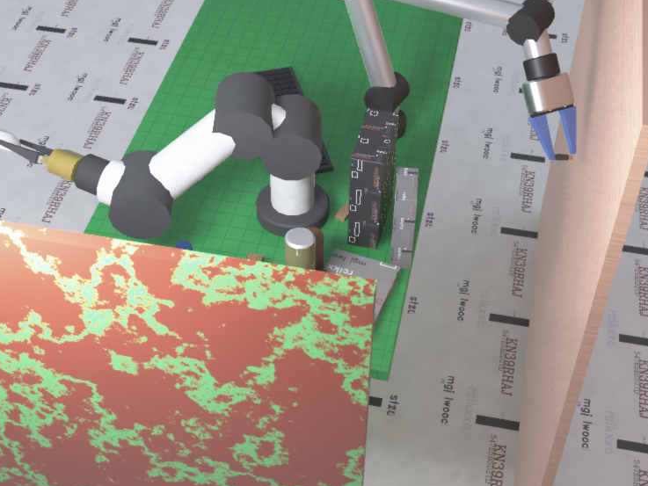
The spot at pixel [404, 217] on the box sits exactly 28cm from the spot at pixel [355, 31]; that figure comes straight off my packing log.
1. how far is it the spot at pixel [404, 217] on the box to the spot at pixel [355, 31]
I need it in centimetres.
28cm
